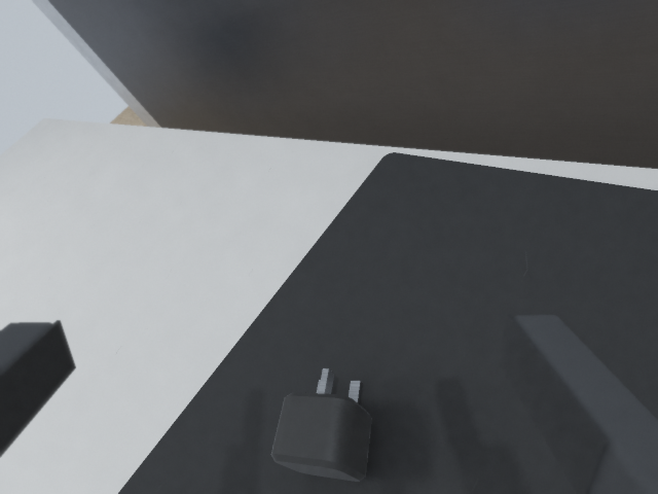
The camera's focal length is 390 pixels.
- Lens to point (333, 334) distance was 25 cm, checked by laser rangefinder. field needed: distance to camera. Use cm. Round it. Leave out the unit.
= 25
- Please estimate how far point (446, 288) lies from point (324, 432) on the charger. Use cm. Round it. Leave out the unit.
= 11
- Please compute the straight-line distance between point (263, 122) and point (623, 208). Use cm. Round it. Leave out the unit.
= 83
